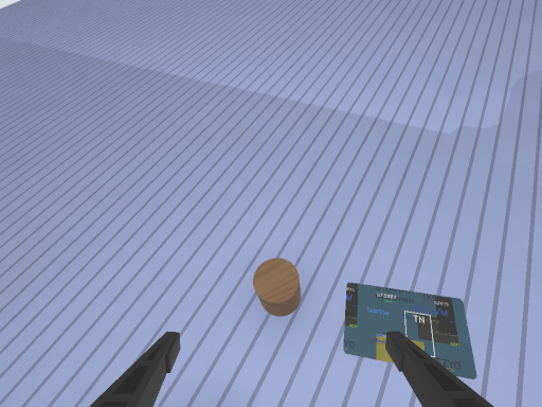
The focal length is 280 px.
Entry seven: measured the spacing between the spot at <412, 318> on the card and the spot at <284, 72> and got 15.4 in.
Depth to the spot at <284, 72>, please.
around 17.8 in
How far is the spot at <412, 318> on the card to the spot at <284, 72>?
15.4 in
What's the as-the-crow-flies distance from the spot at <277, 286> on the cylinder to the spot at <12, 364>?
around 9 in
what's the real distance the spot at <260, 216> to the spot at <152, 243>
around 4.4 in
